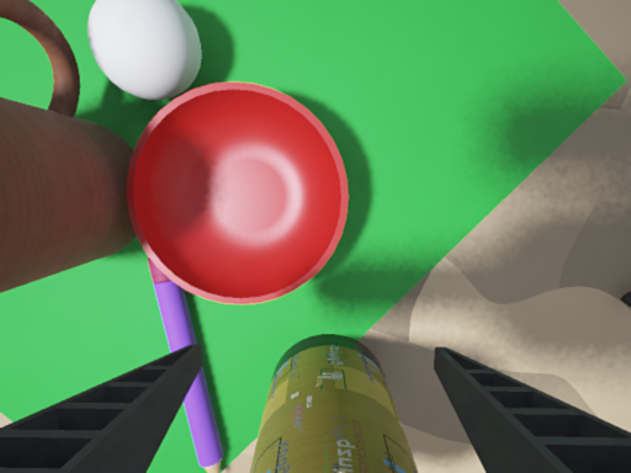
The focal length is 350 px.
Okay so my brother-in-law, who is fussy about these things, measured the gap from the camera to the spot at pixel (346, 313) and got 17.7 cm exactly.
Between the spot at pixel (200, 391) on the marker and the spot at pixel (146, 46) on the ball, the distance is 15.1 cm.
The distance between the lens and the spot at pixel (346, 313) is 17.7 cm.
